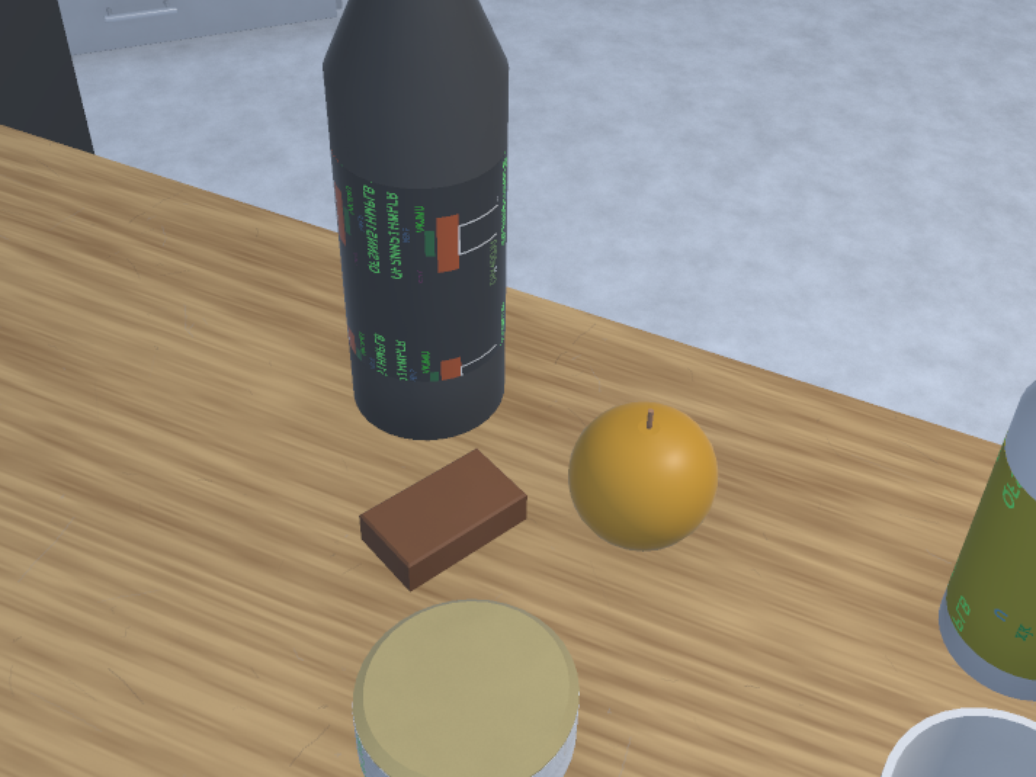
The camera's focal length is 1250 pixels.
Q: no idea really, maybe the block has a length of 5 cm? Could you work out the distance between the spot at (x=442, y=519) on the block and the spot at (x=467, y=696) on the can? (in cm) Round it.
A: 10
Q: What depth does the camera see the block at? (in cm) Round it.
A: 55
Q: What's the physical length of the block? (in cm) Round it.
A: 7
